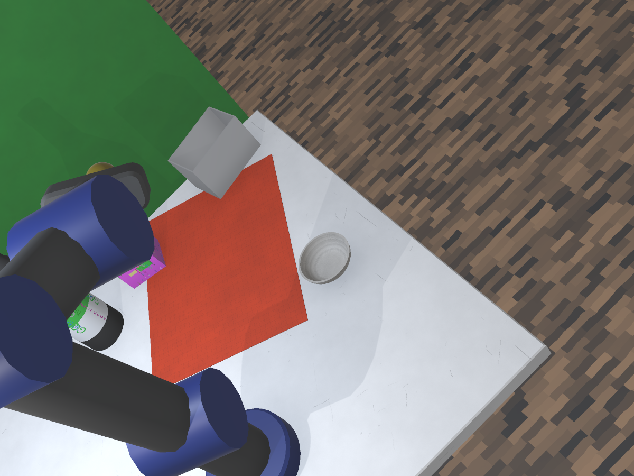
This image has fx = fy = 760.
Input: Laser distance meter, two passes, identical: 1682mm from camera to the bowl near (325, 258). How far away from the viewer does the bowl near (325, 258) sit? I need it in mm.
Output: 1682mm
